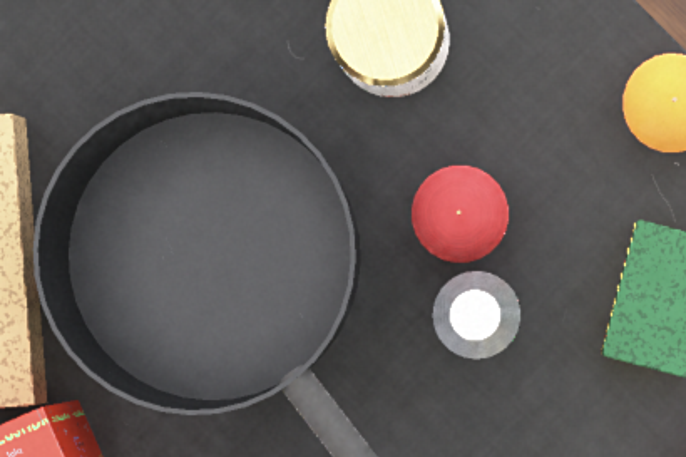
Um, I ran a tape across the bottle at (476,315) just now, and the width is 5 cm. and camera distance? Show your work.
True size = 5.0 cm (given)
Edge pixels: (434, 314), (519, 314)
Size in the image = 519 - 434 = 85 px
Focal length ≈ 3230 px
Distance from the camera = focal length · true size / size in the image = 3230 · 5.0 / 85 = 190.0 cm
